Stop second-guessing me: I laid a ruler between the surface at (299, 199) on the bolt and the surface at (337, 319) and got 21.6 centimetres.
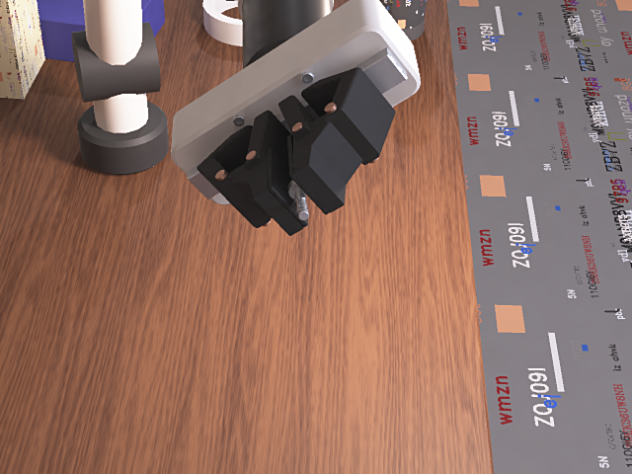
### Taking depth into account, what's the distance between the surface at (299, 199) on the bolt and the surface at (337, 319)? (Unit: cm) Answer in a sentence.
It's 21.6 centimetres, as stated.

